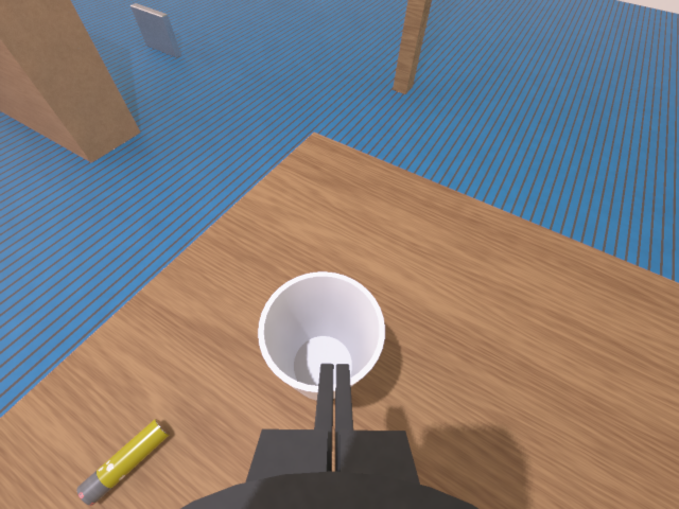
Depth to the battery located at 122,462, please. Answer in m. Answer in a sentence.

The battery located at 122,462 has a depth from the camera of 0.199 metres.

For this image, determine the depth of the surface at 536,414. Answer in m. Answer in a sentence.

The surface at 536,414 has a depth from the camera of 0.236 metres.

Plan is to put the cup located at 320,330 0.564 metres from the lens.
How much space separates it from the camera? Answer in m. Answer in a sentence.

Seen from the camera, the cup located at 320,330 lies at a depth of 0.251 metres.

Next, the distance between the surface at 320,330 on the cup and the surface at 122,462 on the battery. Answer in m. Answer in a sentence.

In the real scene, the surface at 320,330 on the cup and the surface at 122,462 on the battery are separated by 0.145 metres, point to point.

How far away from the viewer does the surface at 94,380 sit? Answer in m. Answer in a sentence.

The surface at 94,380 has a depth from the camera of 0.238 metres.

